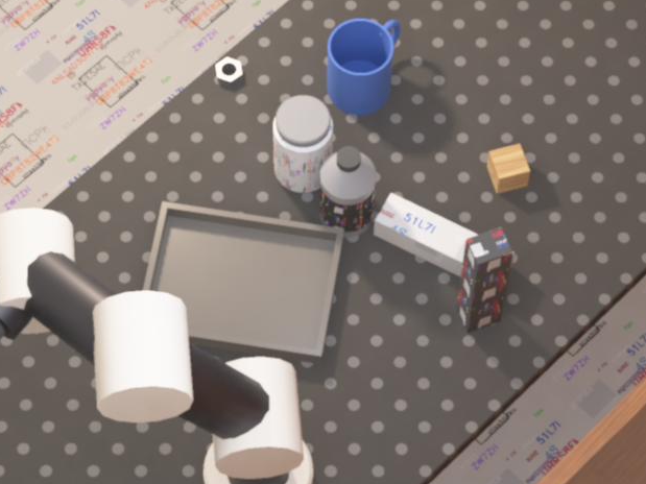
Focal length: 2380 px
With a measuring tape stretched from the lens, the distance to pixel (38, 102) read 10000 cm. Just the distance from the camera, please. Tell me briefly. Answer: About 387 cm, going by the photo. Is 10000 cm a typo?
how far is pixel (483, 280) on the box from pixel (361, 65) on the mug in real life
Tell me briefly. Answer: They're about 43 cm apart.
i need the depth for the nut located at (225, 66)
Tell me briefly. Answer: 314 cm or so.
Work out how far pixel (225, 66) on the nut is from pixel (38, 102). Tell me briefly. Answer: About 81 cm, straight-line.
